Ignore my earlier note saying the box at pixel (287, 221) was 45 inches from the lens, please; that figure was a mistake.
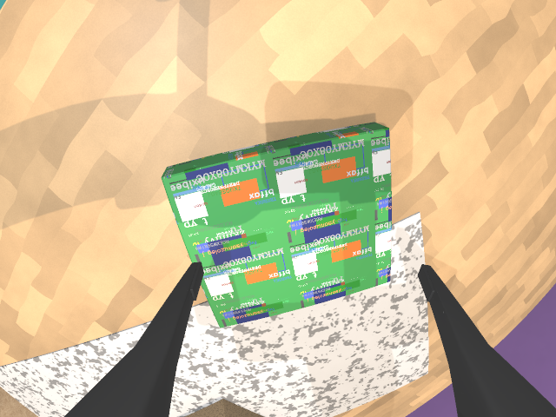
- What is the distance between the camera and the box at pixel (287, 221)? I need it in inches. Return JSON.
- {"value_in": 7.3}
